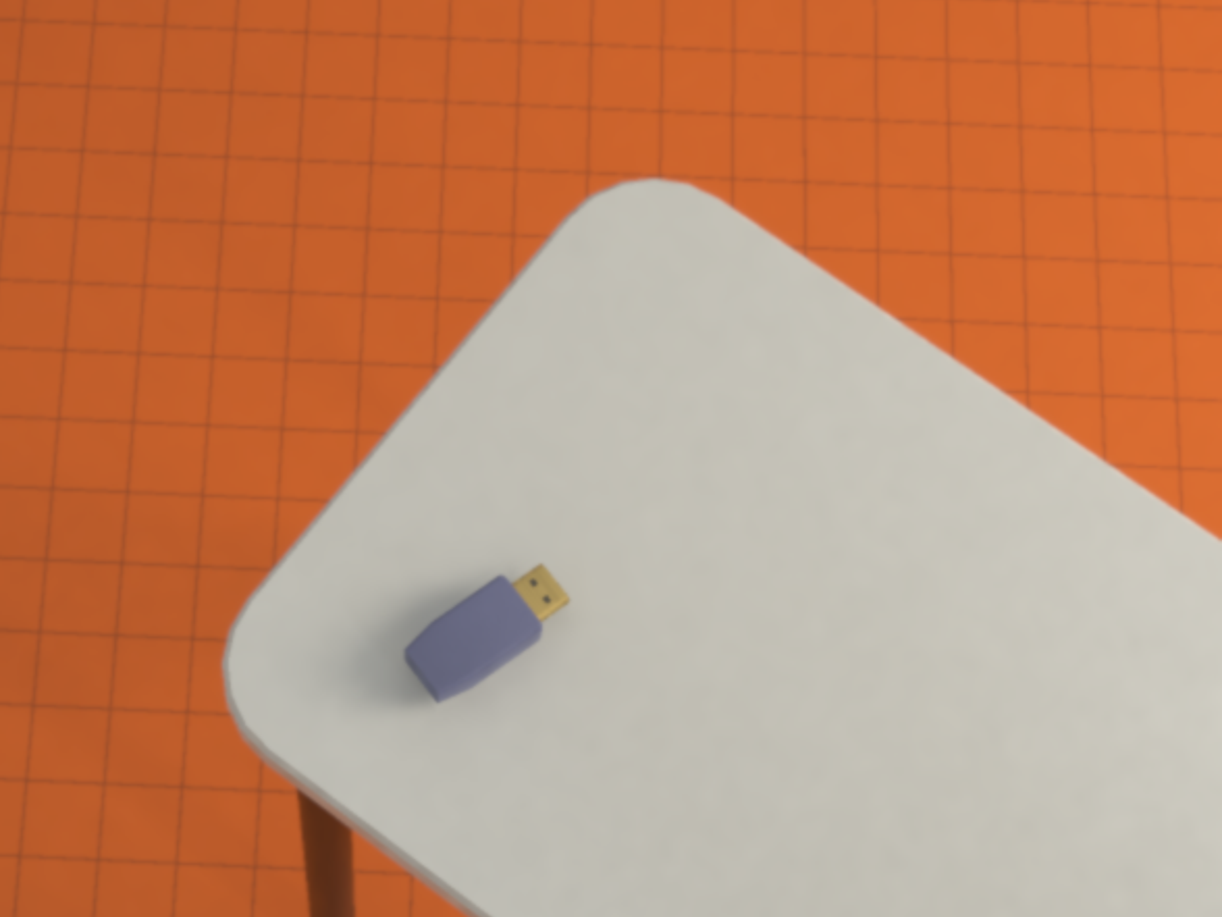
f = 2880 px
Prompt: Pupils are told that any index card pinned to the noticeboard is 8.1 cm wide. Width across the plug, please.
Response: 1.2 cm.

